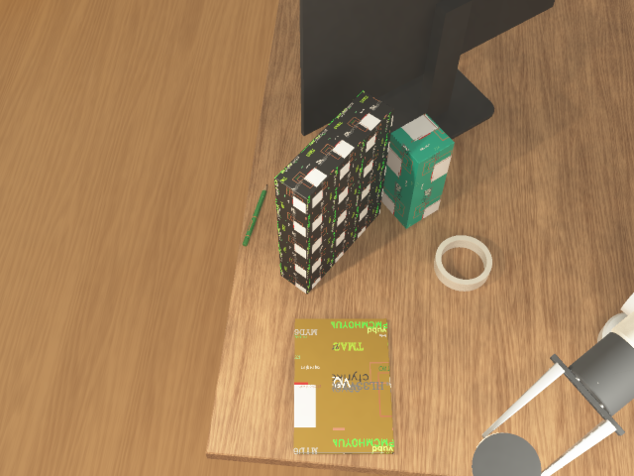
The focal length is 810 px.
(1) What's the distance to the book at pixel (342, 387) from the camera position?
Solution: It's 1.24 m away.
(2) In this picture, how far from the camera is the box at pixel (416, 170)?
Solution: The depth is 1.26 m.
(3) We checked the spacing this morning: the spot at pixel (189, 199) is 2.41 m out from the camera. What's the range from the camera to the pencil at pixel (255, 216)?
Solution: It's 1.4 m away.
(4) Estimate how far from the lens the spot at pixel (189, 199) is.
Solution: That's 2.41 m.
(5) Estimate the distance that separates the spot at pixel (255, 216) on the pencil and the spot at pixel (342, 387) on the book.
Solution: It comes to 0.34 m.
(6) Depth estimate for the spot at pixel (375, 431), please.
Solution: Depth: 1.21 m.
